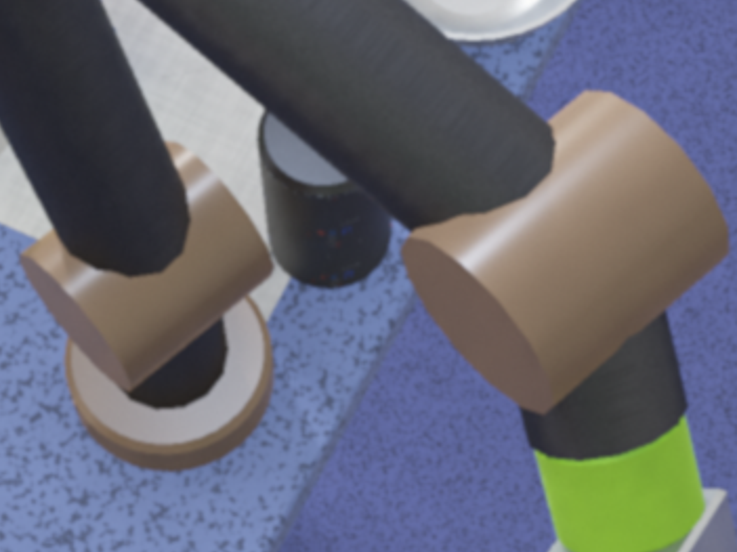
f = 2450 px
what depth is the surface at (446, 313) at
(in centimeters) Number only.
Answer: 89.8
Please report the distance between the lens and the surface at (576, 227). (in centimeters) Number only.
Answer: 85
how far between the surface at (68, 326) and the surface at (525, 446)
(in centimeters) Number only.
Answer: 80.4
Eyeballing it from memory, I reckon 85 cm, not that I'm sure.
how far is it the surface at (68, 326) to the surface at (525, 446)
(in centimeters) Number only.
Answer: 80.4
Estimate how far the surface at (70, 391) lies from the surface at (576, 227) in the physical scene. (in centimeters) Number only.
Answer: 46.1
